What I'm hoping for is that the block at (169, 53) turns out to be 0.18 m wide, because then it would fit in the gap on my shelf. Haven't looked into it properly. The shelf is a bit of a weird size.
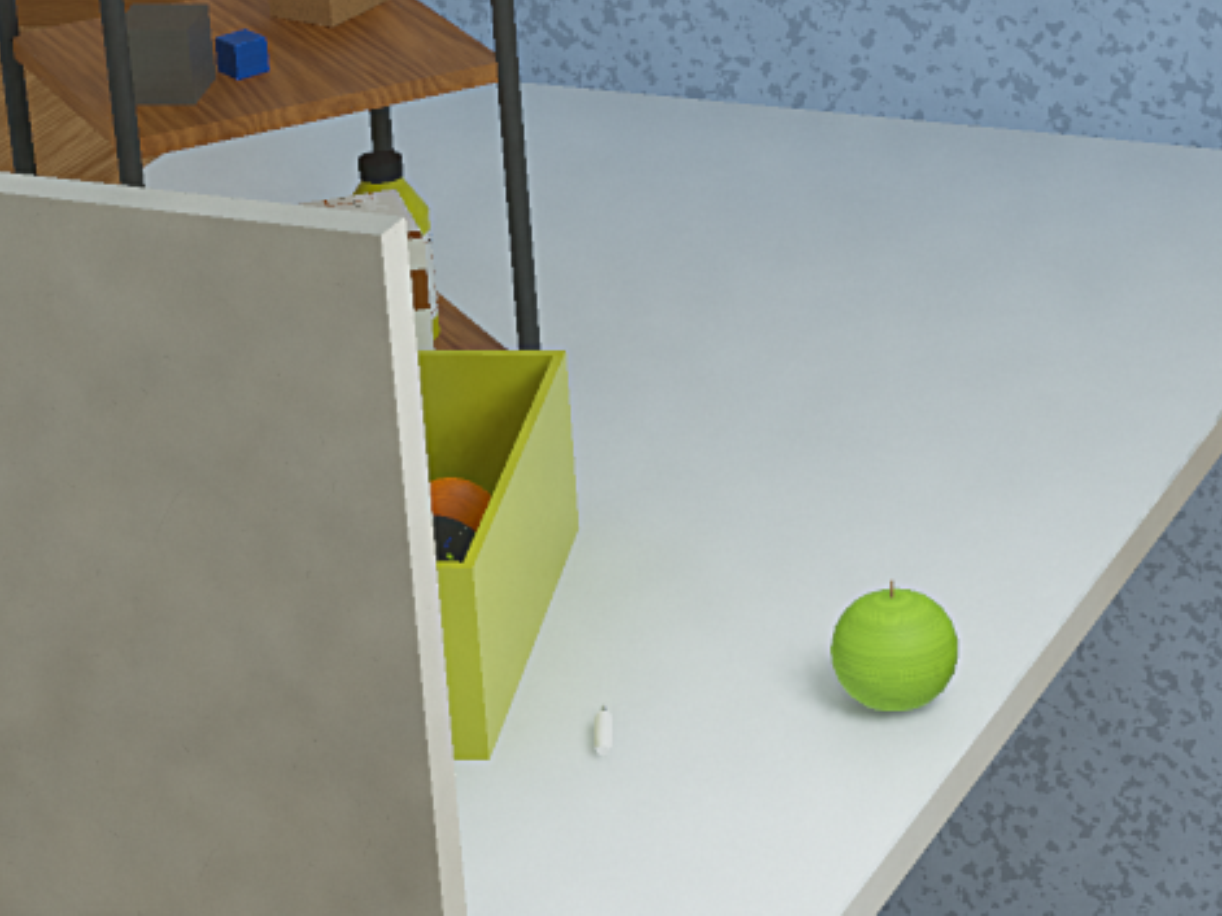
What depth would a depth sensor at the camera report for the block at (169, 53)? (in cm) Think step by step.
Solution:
Physical span ≈ 5.3 cm
Opposite edges: (131, 54), (211, 54)
Span in pixels = 211 − 131 = 80 px
Focal length ≈ 4350 px
Distance = focal length × physical span / span in pixels = 4350 × 5.3 / 80 = 288.2 cm
